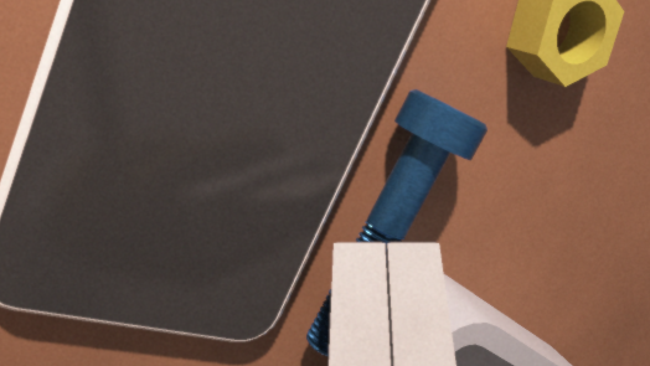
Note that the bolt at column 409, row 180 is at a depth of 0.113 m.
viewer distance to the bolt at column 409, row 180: 0.113 m
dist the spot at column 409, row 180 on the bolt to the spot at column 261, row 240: 0.033 m
